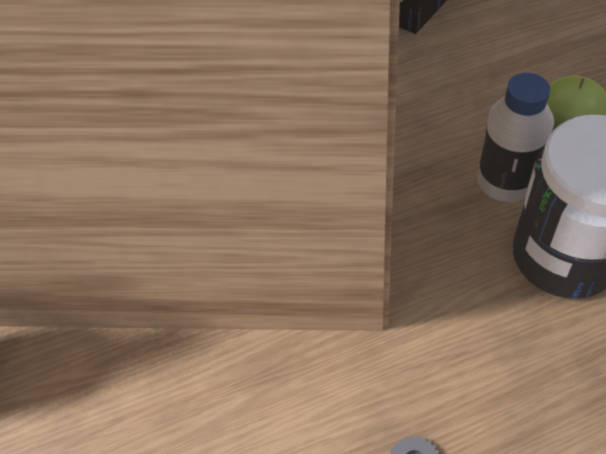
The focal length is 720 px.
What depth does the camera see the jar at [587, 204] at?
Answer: 16.9 inches
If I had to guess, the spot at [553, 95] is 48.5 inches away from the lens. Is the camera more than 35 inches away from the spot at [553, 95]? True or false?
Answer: false
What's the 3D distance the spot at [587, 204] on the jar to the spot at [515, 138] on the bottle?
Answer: 3.9 inches
